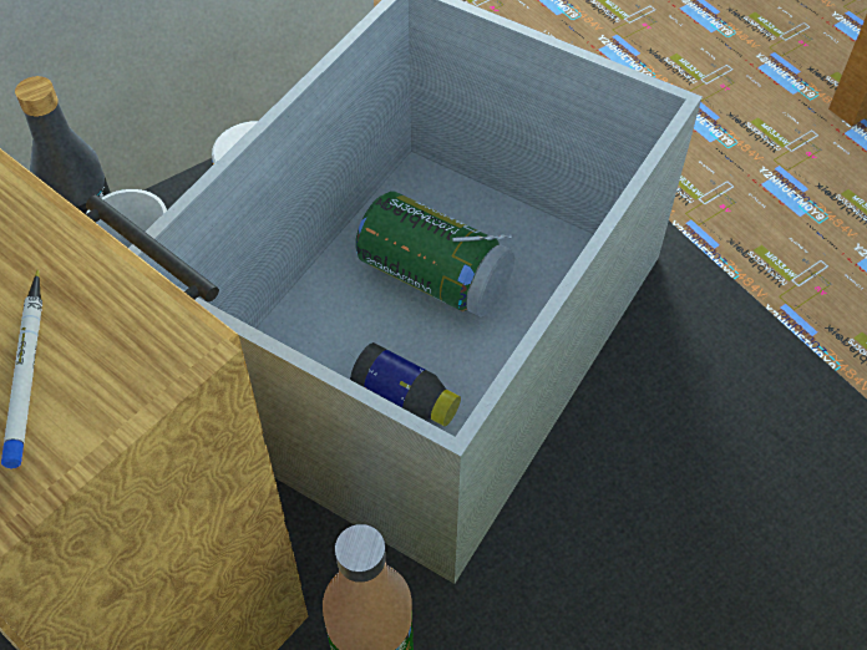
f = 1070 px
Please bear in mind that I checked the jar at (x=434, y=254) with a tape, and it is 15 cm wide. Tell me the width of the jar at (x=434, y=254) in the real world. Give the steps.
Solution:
True size ≈ 15.0 cm (given)
There's nothing to calculate: the width is 15.0 cm.
